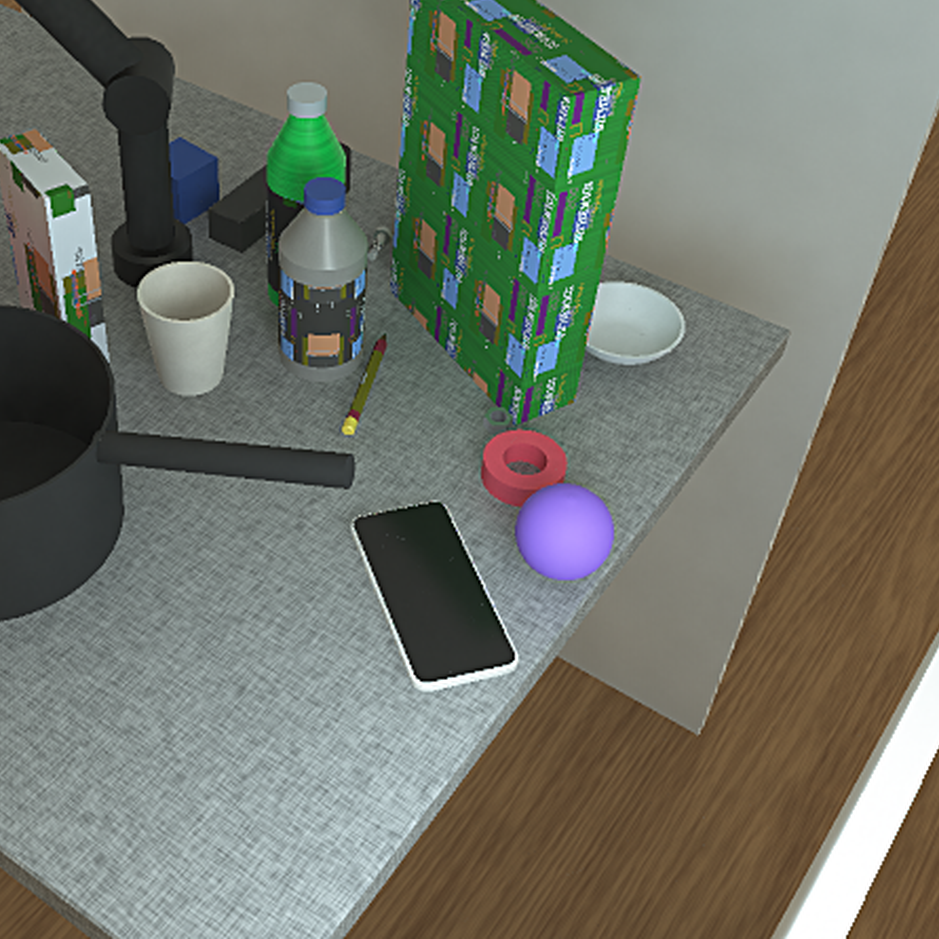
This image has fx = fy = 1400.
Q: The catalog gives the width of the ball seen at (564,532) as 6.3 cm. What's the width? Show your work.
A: True size: about 6.3 cm, as given
There's nothing to calculate: the width is 6.3 cm.
